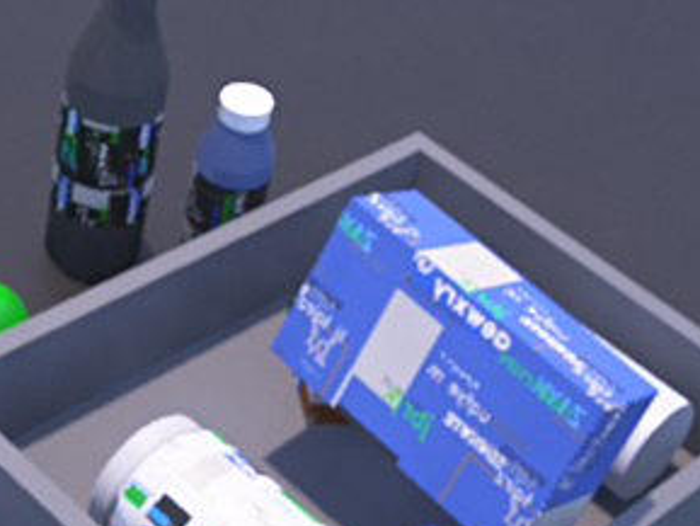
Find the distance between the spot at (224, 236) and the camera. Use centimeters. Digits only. 114.1
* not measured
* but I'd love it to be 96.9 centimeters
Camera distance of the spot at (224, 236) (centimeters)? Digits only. 114.1
